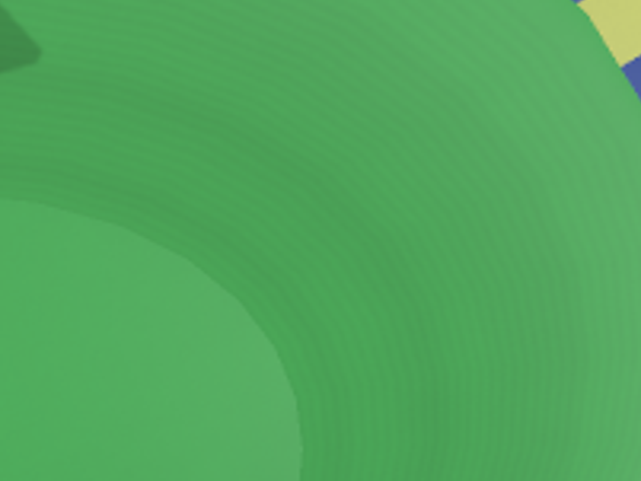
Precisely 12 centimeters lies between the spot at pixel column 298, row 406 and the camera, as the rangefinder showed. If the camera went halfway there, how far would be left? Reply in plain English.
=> That would be 6 centimeters.
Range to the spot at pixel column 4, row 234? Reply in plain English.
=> That's 9.2 centimeters.
